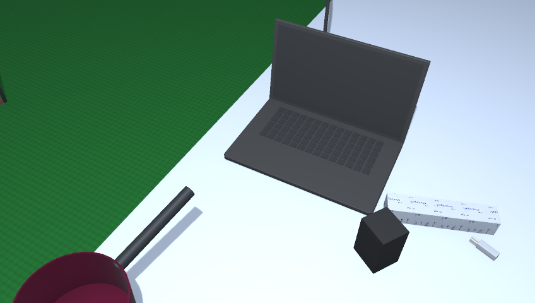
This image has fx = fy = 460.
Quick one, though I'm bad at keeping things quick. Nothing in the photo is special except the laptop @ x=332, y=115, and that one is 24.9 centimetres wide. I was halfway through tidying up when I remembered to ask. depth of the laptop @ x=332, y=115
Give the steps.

True size = 24.9 cm (from the question)
Opposite edges: (270, 89), (404, 140)
Size in pixels = sqrt((404 - 270)**2 + (140 - 89)**2) = 143 px
Depth = focal length * true size / size in pixels = 460 * 24.9 / 143 = 80.1 cm
